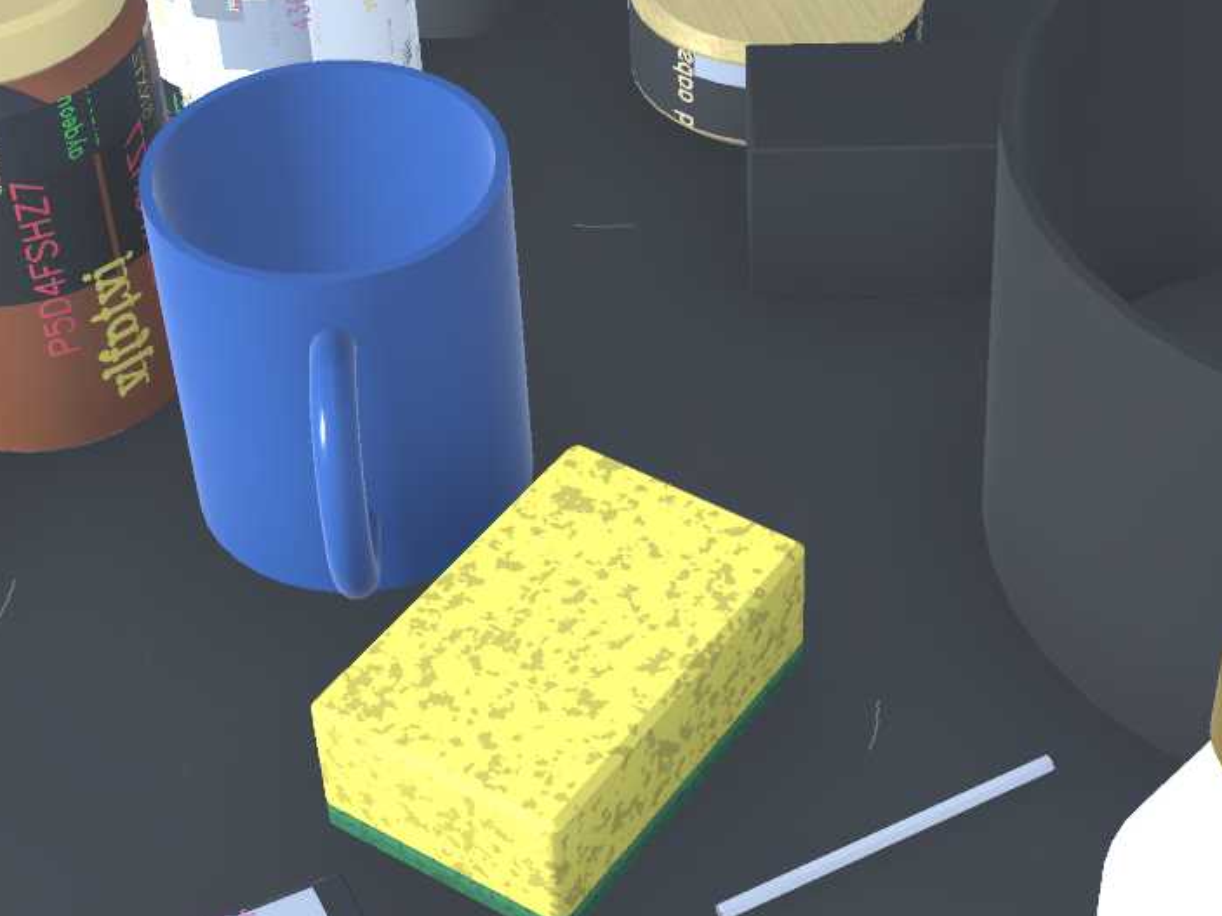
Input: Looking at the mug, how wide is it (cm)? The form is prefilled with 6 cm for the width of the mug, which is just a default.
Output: About 7.9 cm.
